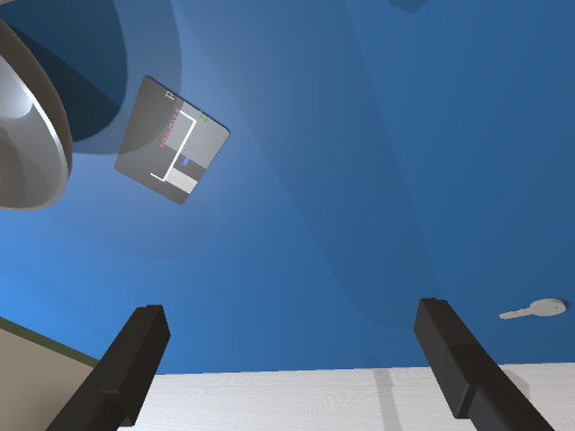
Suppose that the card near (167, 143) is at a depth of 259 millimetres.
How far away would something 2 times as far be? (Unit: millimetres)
518 millimetres.
